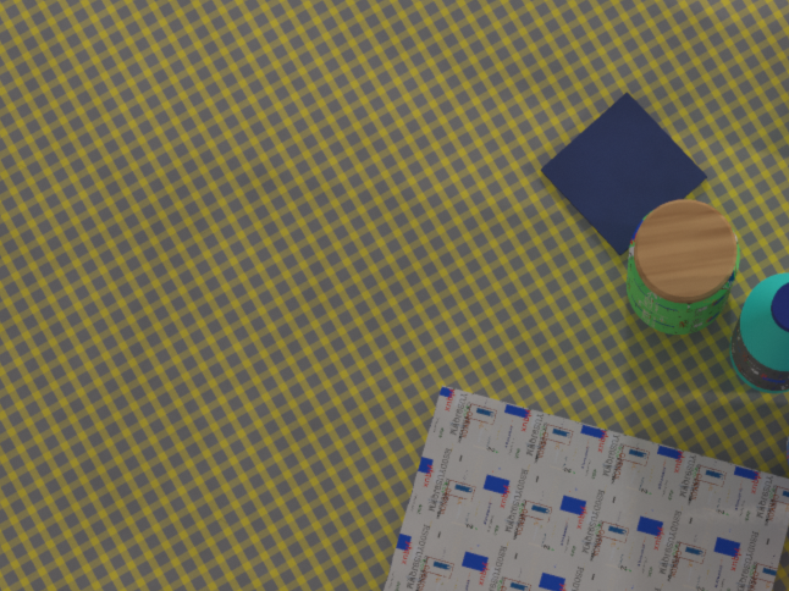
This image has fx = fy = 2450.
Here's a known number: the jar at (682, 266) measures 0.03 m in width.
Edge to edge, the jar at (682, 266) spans 0.03 m.
